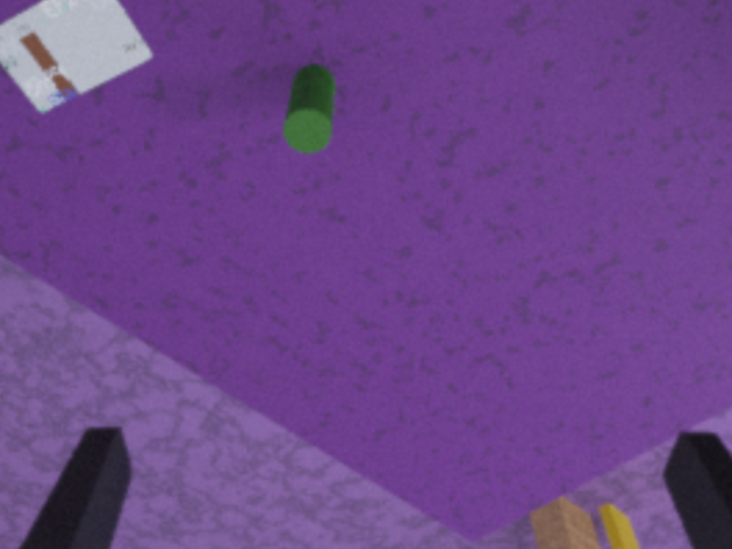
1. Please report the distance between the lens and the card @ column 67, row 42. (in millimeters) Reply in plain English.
Seen from the camera, the card @ column 67, row 42 lies at a depth of 391 millimeters.
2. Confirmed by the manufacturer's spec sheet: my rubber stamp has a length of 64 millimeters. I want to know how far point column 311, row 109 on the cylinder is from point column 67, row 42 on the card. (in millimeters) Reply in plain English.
Going straight from point column 311, row 109 on the cylinder to point column 67, row 42 on the card covers 164 millimeters.
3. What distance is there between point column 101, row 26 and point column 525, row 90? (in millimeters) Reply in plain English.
Going straight from point column 101, row 26 to point column 525, row 90 covers 258 millimeters.
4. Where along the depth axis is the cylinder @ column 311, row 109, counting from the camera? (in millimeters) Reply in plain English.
The depth at the cylinder @ column 311, row 109 is 348 millimeters.
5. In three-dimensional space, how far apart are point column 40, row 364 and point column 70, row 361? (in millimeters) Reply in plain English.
Measured in 3D, the distance from point column 40, row 364 to point column 70, row 361 is 83 millimeters.
